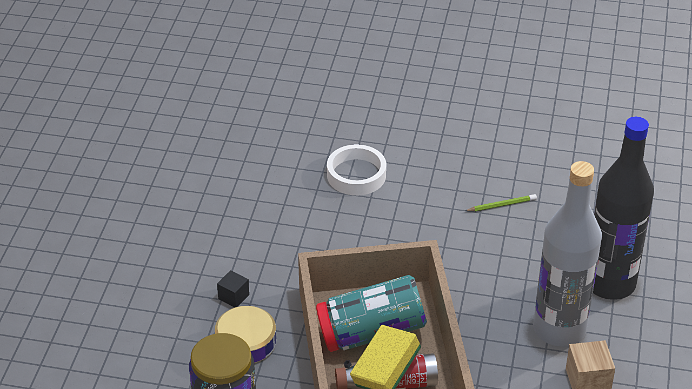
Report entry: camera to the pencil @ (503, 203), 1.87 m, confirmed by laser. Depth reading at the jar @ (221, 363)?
1.55 m
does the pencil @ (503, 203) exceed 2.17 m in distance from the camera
nope
